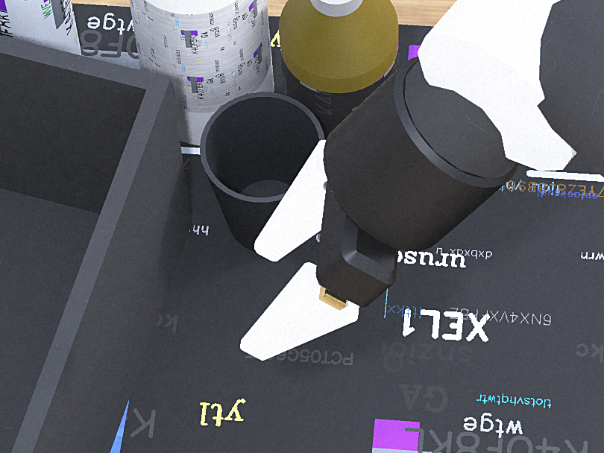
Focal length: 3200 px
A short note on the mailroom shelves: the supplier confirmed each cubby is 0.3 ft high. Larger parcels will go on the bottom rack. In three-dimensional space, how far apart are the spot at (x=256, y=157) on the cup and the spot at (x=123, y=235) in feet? 0.6 ft
